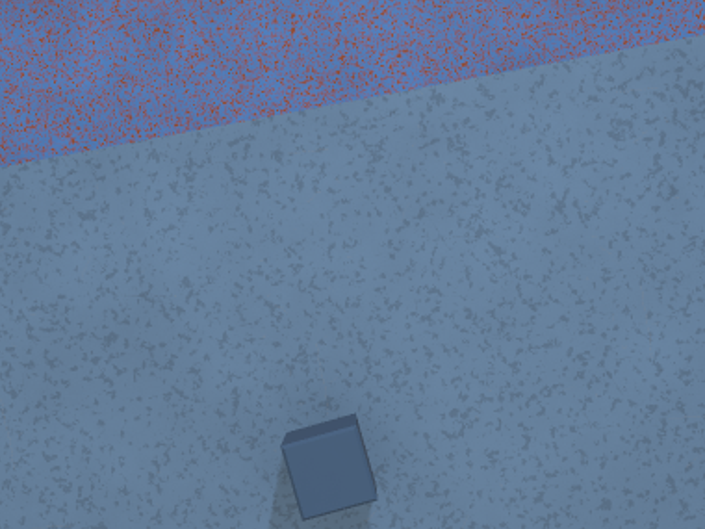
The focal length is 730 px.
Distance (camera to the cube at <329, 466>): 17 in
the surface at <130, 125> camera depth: 19.3 in
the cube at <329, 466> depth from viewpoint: 17 in
